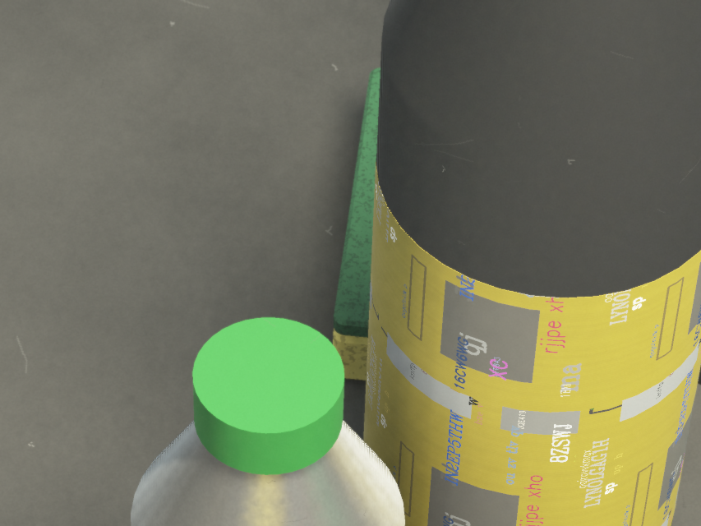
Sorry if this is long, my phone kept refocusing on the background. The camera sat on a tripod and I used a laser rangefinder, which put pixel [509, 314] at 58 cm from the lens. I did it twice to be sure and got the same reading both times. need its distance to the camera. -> The stated value is 58 cm.
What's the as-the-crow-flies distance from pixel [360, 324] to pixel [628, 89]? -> Straight line: 20.7 cm.
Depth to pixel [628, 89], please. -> 54.2 cm from the camera.
